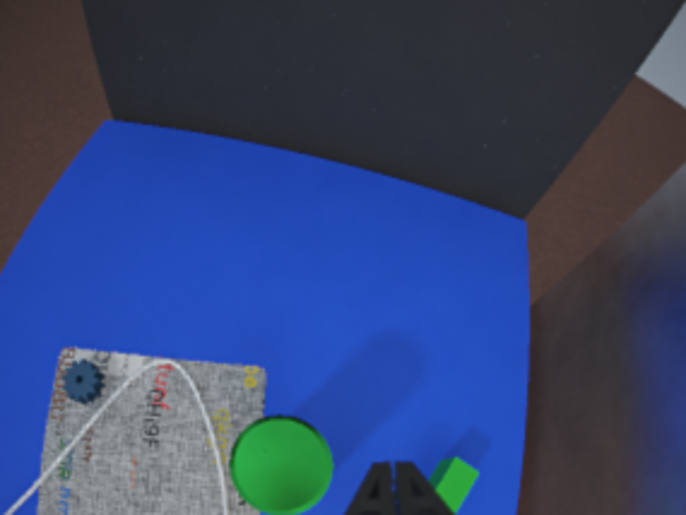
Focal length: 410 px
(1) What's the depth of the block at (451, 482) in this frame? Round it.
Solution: 30 cm
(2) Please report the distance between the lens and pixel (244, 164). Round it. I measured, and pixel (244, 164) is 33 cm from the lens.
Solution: 33 cm
